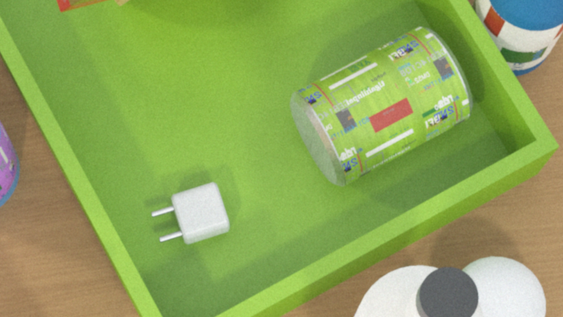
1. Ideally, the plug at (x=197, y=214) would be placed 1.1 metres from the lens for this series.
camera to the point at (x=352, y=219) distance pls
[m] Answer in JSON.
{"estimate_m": 1.06}
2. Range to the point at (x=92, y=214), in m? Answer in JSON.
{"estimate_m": 0.981}
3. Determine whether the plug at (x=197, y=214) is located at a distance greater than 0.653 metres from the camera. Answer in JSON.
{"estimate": true}
